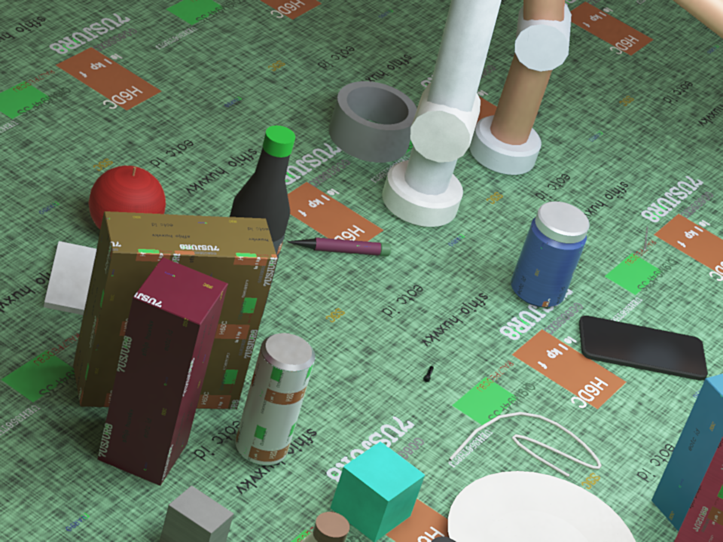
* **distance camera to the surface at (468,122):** 2.41 metres
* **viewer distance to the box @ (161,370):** 1.98 metres
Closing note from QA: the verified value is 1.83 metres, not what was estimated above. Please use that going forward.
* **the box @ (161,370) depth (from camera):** 1.83 metres
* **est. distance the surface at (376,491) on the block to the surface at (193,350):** 0.21 metres
